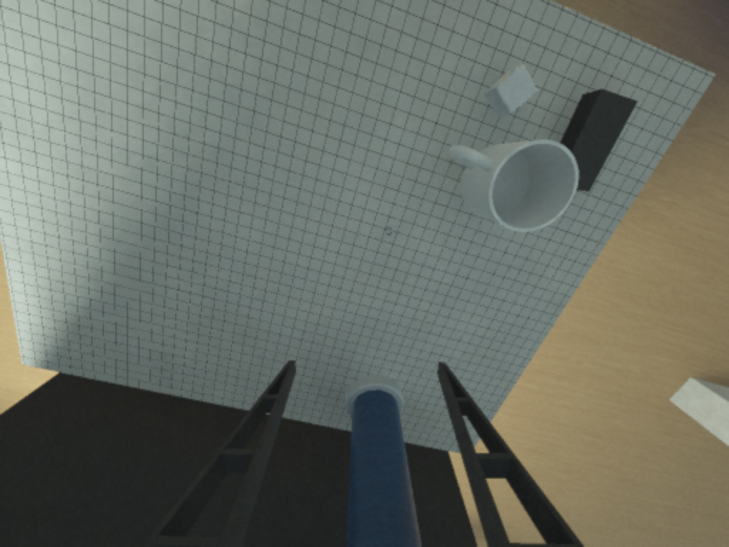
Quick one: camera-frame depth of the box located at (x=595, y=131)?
28.5 centimetres
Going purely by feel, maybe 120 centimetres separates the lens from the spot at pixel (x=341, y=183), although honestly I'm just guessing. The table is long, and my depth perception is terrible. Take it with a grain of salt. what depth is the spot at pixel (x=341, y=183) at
32.4 centimetres
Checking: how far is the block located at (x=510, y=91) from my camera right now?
26.8 centimetres
